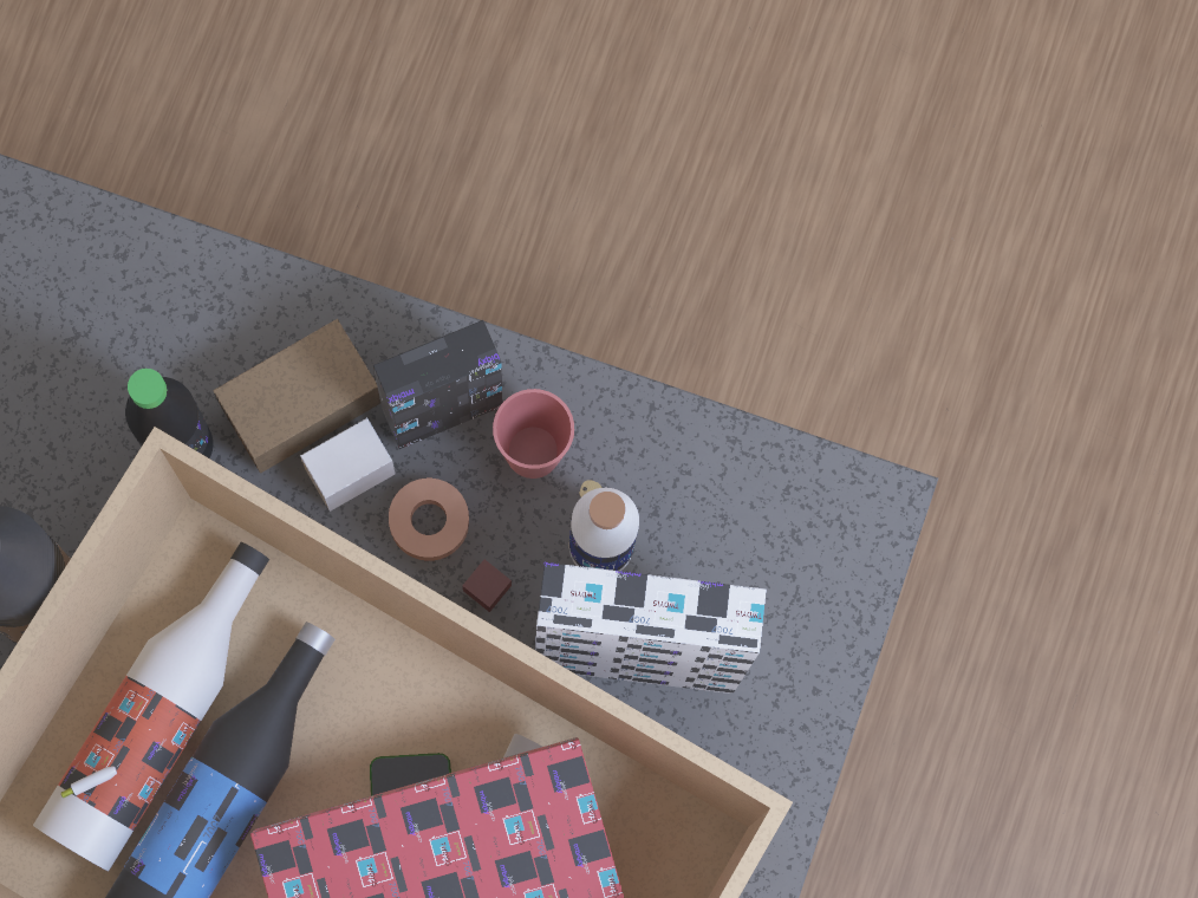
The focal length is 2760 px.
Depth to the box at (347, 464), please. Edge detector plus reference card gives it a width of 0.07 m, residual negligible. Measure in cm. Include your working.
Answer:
Actual size ≈ 7.0 cm (your figure)
Edges: (313, 484), (382, 445)
Size in pixels = √((382 − 313)² + (484 − 445)²) = 79 px
Distance = focal length × actual size ÷ size in pixels = 2760 × 7.0 ÷ 79 = 244.6 cm
